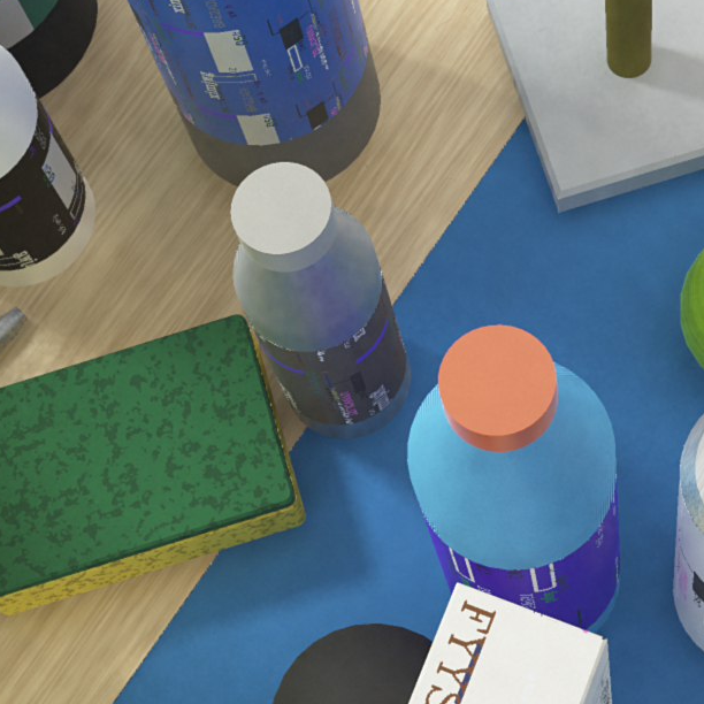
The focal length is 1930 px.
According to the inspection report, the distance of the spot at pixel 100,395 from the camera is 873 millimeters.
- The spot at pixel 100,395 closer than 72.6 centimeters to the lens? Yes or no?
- no
